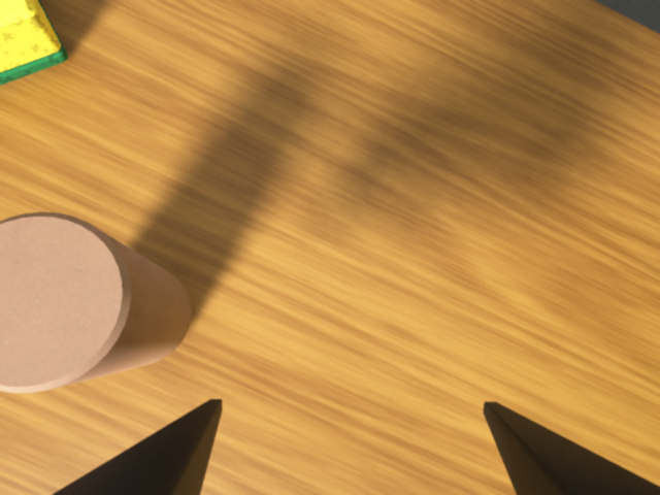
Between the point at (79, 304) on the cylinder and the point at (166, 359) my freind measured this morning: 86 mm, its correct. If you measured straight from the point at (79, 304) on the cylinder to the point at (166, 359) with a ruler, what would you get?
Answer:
According to the information above, 86 mm.
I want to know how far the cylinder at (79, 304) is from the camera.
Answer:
96 mm.
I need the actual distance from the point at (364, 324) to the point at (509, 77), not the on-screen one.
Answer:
Straight line: 152 mm.
